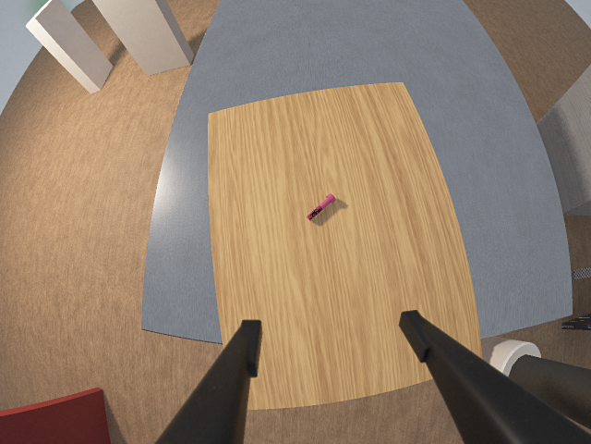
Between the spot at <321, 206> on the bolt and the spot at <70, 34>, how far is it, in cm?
207.6 cm.
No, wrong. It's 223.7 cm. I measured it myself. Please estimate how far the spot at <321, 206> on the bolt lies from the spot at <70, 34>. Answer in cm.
223.7 cm.
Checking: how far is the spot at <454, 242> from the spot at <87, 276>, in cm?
162.1 cm.
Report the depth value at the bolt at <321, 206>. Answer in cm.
35.8 cm.
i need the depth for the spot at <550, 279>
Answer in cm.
29.6 cm.
